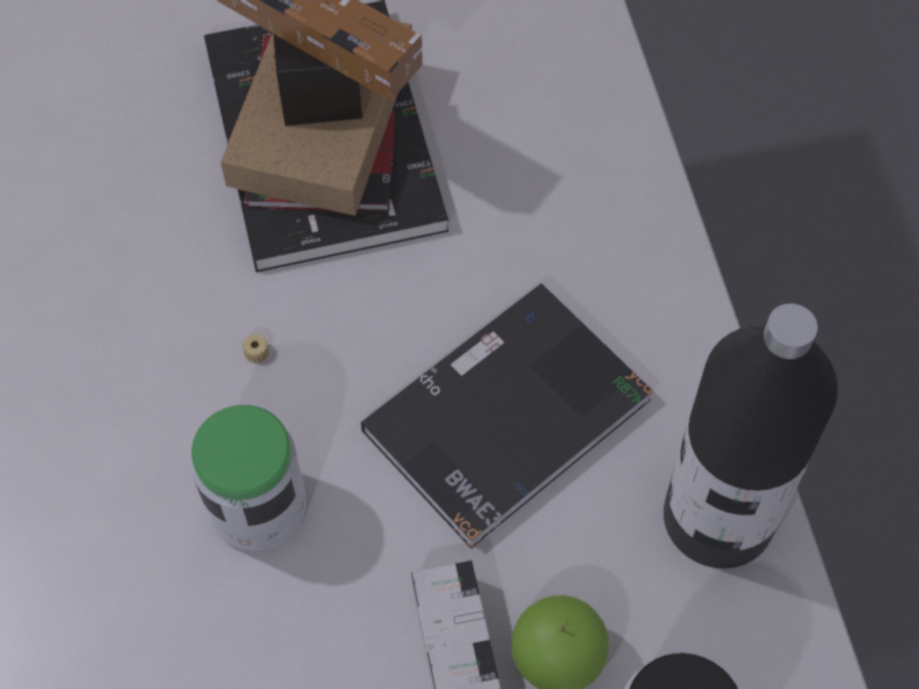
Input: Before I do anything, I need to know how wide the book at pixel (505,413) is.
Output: 136 millimeters
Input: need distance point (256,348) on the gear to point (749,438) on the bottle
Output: Somewhere around 452 millimeters.
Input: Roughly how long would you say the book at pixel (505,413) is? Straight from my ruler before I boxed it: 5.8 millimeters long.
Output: It looks closer to 199 millimeters, so I'd double-check that 5.8 millimeters.
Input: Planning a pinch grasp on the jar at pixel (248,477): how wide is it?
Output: Approximately 75 millimeters.
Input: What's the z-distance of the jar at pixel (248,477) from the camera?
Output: I'd say 1140 millimeters.
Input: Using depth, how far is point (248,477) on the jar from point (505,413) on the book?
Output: Looks like 231 millimeters.
